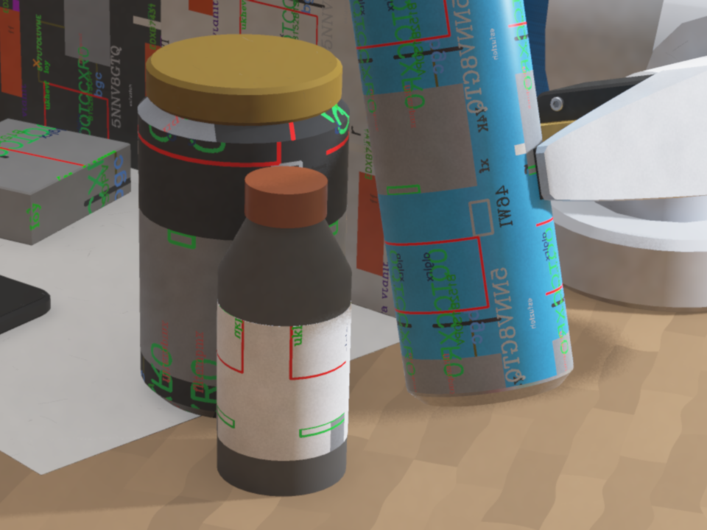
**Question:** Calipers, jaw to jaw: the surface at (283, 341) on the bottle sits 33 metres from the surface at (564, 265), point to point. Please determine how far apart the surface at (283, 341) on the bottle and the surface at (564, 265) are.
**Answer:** I think there's been a mix-up: it looks like 0.244 metres, not 33 metres.

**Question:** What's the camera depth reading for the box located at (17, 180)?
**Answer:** Roughly 1.039 metres.

